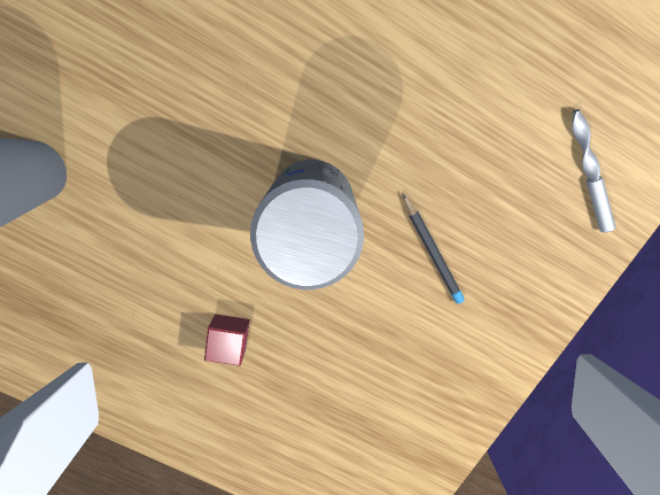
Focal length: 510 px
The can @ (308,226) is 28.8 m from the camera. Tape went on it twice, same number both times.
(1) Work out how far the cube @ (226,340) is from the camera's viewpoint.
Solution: 40.7 cm
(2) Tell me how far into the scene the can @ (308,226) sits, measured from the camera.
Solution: I think there's been a mix-up: it looks like 28.8 cm, not 28.8 m.
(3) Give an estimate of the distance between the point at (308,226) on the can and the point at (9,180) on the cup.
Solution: 18.9 cm
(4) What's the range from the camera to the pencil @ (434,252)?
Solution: 41.2 cm
